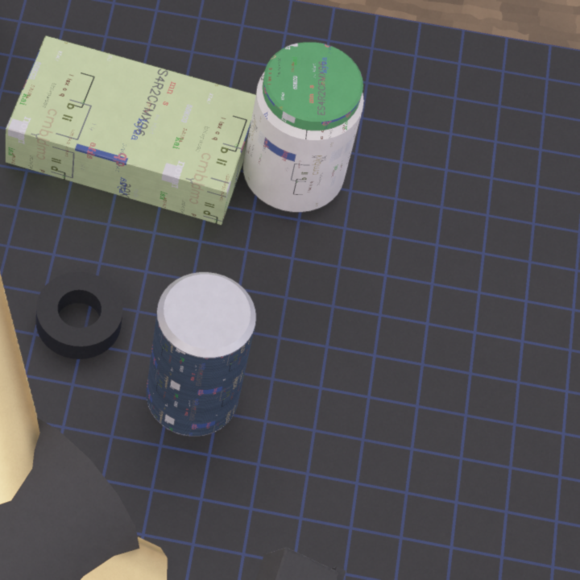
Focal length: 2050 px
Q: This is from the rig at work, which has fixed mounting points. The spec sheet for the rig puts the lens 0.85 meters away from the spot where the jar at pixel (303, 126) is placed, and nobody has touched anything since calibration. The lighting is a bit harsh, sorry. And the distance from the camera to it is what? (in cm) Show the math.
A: Distance from the camera = 85.0 cm, as given
Answer: 85.0 cm
